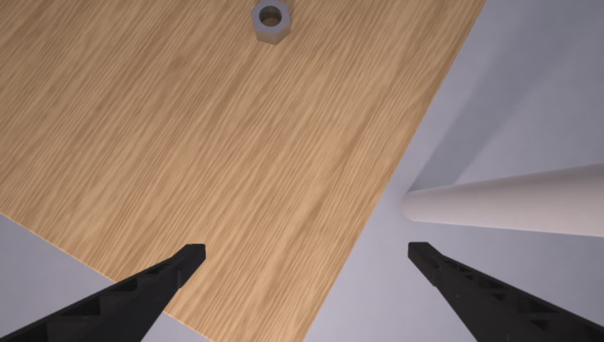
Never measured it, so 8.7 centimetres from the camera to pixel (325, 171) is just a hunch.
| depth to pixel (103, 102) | 26.5 centimetres |
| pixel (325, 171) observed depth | 26.6 centimetres |
